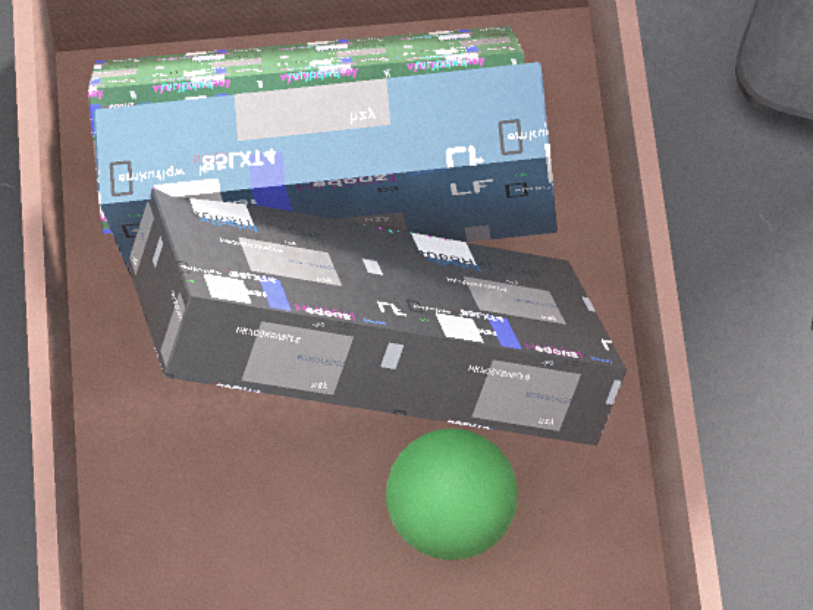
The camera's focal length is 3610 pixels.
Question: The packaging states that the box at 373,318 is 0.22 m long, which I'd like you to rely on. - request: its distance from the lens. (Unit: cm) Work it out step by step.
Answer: Physical span: about 22.0 cm (as stated)
Endpoints: (133, 278), (621, 361)
Span in the image = sqrt((621 - 133)^2 + (361 - 278)^2) = 495 px
Depth = focal length * physical span / span in the image = 3610 * 22.0 / 495 = 160.4 cm
